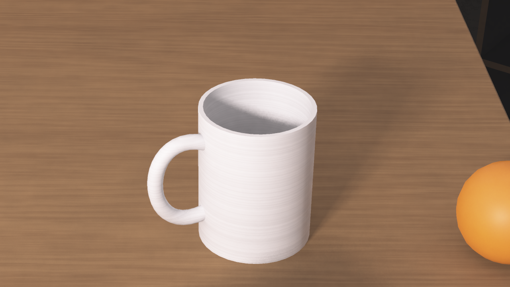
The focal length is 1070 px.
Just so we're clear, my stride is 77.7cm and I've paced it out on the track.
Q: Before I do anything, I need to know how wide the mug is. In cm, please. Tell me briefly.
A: Maybe 10.4cm.
